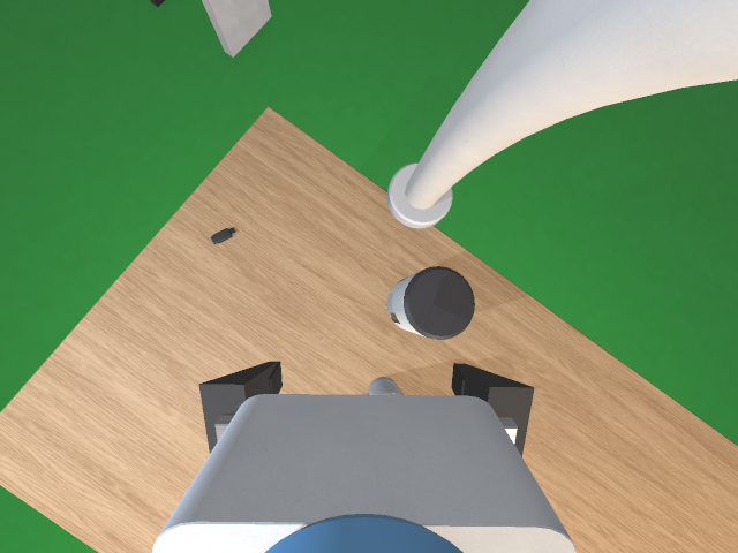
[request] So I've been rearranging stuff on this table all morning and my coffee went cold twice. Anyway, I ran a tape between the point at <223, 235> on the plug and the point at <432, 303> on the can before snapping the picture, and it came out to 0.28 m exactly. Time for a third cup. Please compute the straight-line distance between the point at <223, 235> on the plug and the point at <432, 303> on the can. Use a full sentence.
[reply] Measured in 3D, the distance from the point at <223, 235> on the plug to the point at <432, 303> on the can is 0.28 m.
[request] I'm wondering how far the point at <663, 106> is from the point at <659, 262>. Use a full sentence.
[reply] As the crow flies, the point at <659, 262> to the point at <663, 106> is 0.901 m.
